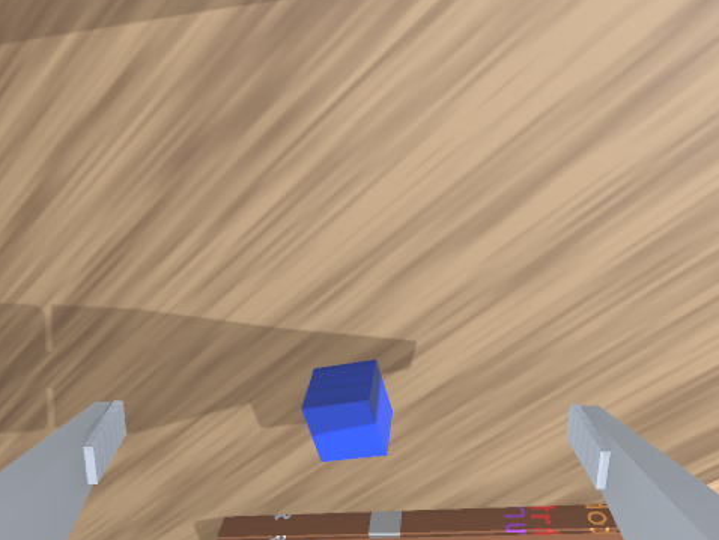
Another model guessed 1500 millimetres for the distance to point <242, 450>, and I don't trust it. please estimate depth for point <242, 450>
Approx. 210 millimetres.
